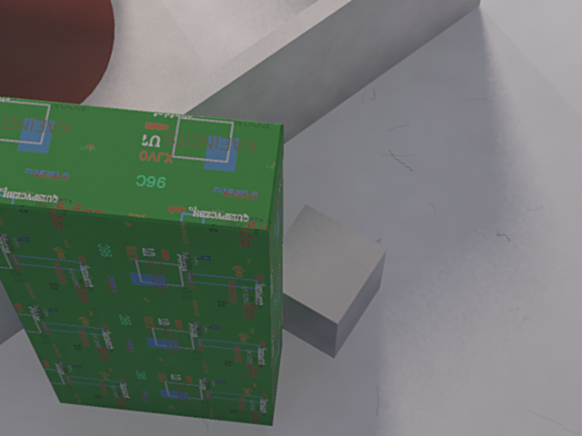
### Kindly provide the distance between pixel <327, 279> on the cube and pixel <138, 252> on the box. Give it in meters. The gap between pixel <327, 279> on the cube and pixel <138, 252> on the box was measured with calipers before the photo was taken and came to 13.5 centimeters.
0.135 metres

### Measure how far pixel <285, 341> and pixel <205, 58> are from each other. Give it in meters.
0.14 metres

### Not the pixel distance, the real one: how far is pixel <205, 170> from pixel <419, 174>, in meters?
0.212 metres

